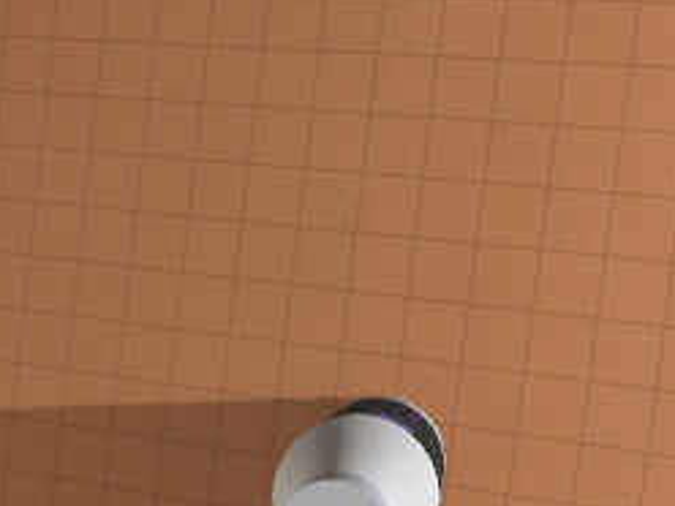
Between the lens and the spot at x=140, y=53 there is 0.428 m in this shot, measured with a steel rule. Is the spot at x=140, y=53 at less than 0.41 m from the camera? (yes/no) No.
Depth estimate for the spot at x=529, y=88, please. It's 0.394 m away.
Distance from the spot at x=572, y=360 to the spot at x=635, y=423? 0.041 m
